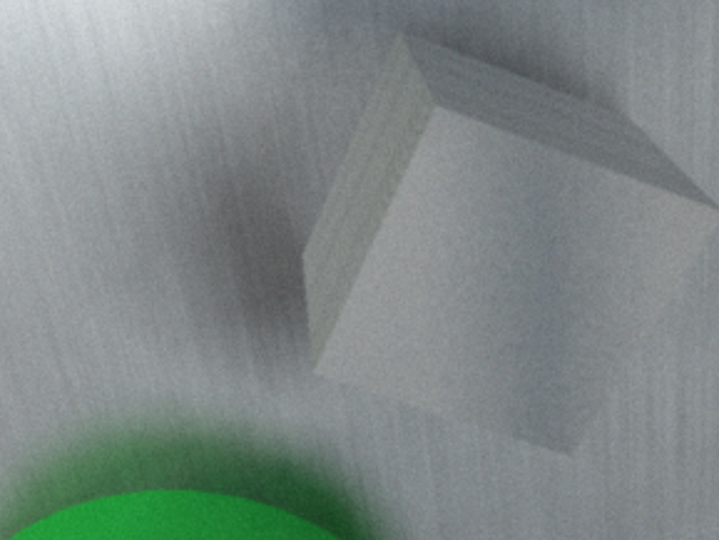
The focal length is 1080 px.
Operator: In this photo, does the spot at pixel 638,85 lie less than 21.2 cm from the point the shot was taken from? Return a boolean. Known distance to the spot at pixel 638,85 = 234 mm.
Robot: false
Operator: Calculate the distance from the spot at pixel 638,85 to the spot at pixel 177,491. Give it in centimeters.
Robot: I get 14.2 cm.
